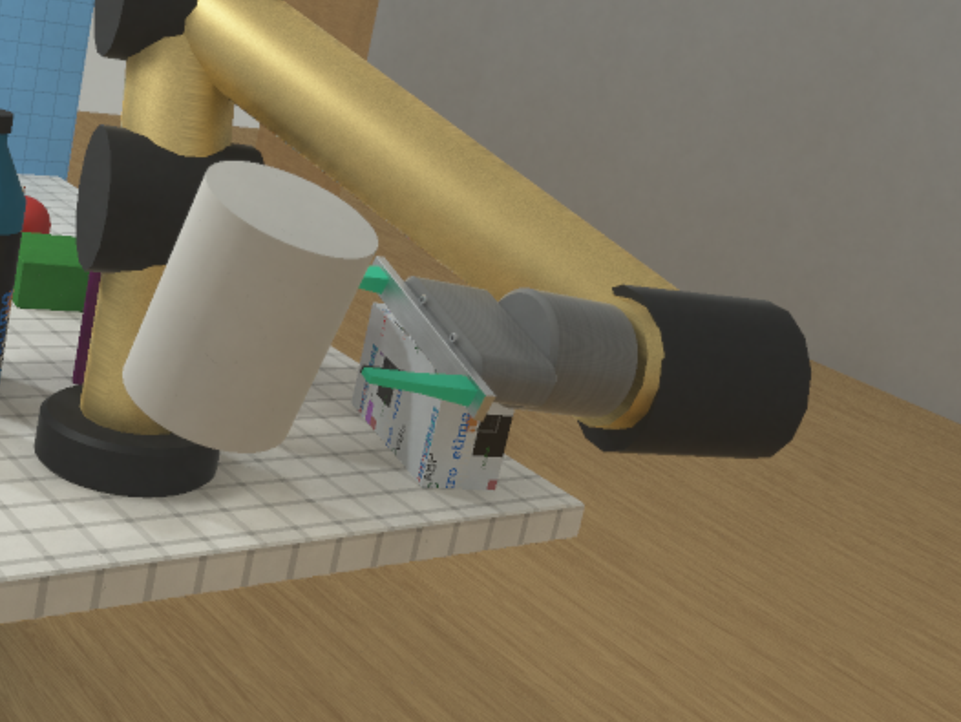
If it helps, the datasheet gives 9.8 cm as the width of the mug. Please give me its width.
9.8 cm
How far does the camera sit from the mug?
75.7 cm
